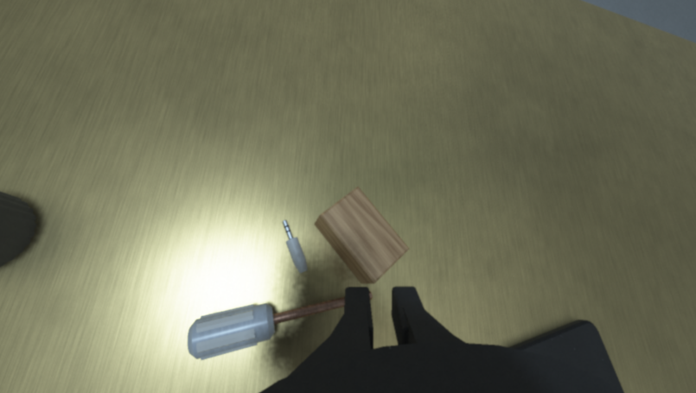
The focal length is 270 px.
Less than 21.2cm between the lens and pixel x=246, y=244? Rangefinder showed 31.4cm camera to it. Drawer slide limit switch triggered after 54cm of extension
Nope.
